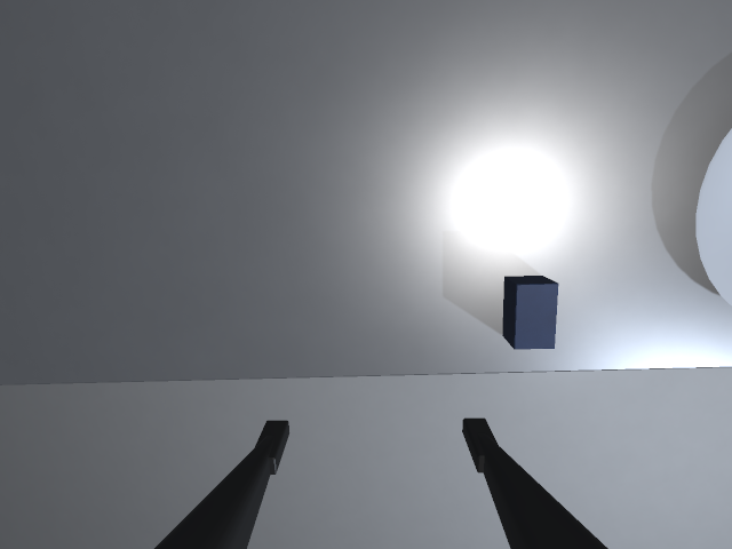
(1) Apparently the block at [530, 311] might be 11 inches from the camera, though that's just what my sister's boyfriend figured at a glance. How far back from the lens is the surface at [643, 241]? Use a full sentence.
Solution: The camera depth at the surface at [643, 241] is 13.1 inches.
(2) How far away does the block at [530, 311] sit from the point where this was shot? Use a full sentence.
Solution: The block at [530, 311] sits 12.4 inches from the camera.
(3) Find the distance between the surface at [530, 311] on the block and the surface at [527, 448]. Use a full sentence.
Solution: The surface at [530, 311] on the block and the surface at [527, 448] are 37.1 inches apart.
